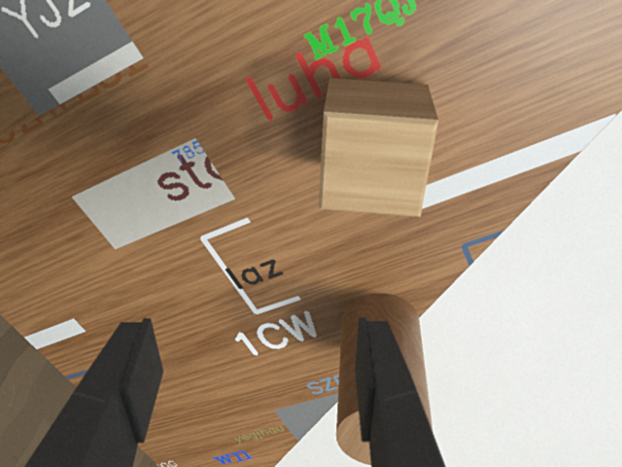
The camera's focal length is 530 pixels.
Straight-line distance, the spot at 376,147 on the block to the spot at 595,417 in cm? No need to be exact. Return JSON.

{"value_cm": 17}

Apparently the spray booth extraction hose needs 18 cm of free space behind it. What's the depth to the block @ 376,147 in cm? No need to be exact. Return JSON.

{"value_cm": 14}

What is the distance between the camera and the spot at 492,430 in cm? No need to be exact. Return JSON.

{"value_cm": 24}

